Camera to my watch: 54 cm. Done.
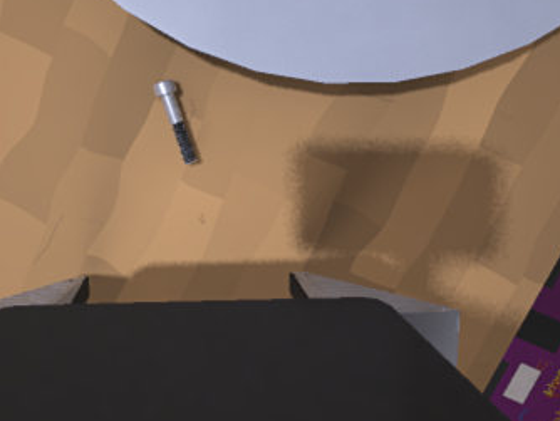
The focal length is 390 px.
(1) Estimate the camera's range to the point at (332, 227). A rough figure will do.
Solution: 16 cm
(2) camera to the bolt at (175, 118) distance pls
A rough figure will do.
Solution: 13 cm
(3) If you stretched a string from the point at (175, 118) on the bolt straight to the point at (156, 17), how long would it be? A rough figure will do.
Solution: 3 cm
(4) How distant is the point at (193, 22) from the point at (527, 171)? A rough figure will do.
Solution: 14 cm
